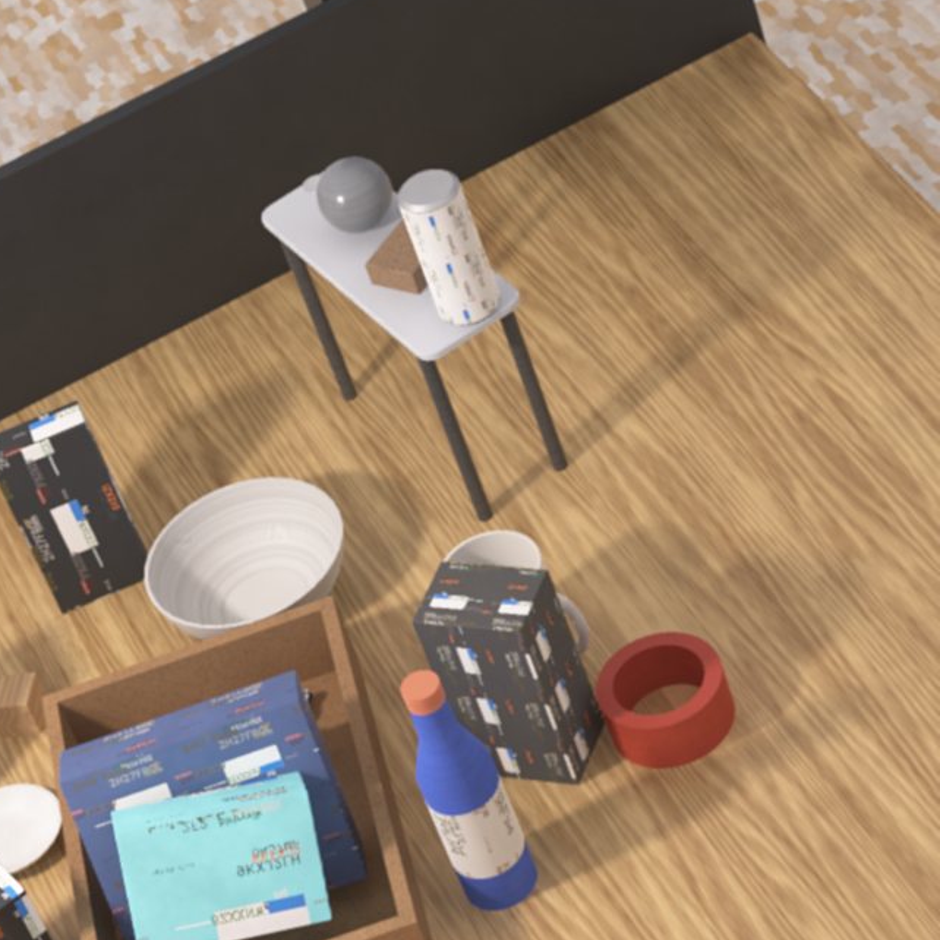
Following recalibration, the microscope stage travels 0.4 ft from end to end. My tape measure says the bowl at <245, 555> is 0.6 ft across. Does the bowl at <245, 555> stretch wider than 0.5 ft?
Yep
